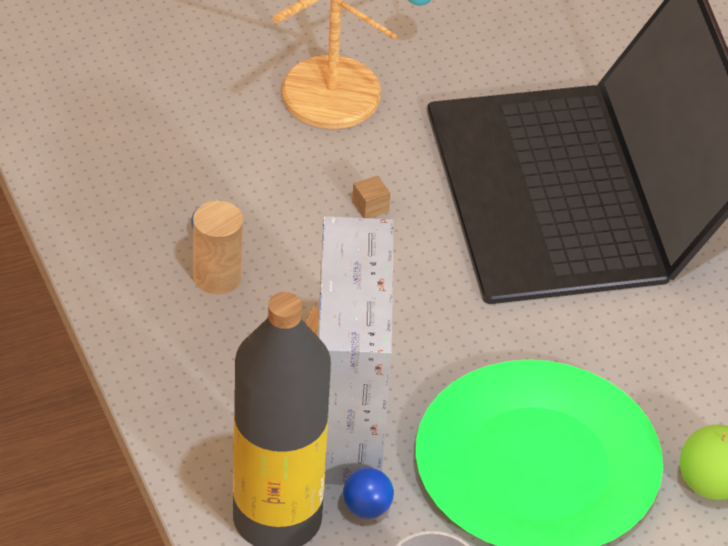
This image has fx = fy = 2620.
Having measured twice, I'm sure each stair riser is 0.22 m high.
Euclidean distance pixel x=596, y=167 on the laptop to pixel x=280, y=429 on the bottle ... 0.65 m
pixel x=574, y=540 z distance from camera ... 2.55 m
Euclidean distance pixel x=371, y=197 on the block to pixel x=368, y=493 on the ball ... 0.41 m
